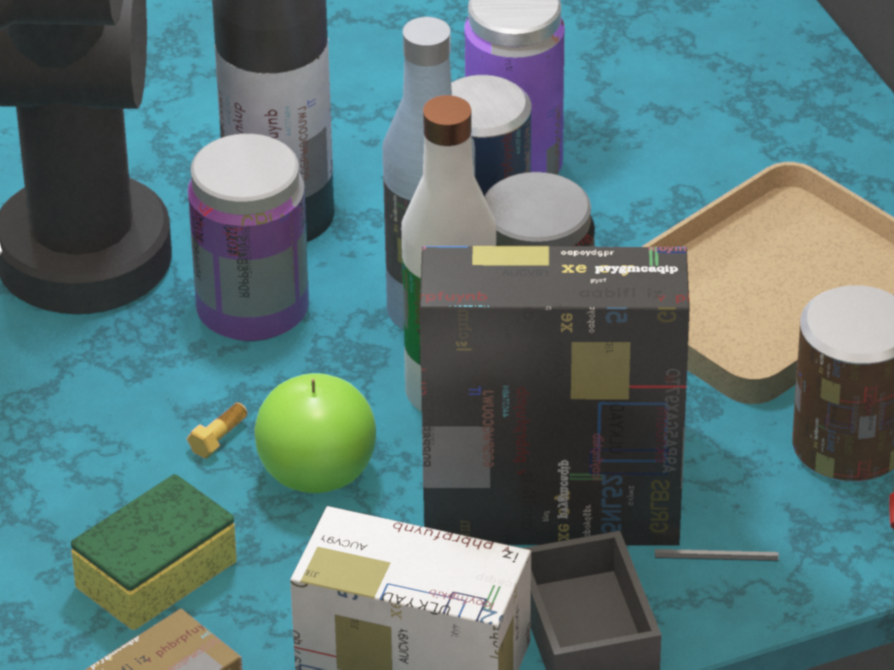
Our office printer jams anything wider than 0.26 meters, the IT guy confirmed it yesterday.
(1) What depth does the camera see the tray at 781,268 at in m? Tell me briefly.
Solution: Close to 2.57 meters.
